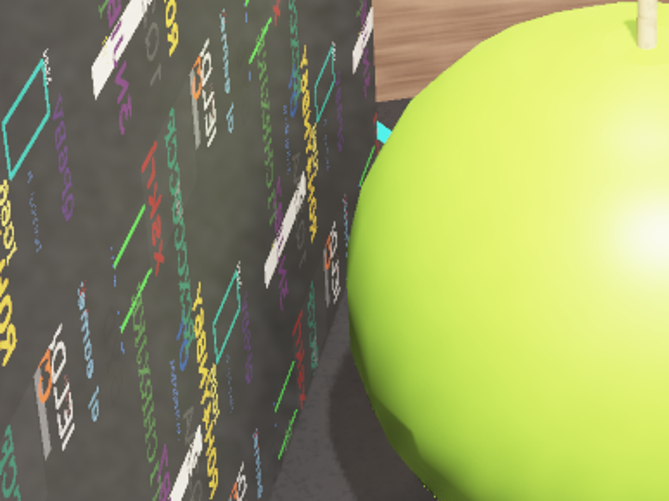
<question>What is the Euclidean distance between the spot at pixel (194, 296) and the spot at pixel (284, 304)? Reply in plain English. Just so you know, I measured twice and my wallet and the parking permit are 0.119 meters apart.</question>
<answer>Straight line: 0.051 meters.</answer>
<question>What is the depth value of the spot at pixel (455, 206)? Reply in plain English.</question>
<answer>About 0.313 meters.</answer>
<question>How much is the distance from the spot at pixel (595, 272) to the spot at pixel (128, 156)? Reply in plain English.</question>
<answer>Around 0.057 meters, point to point.</answer>
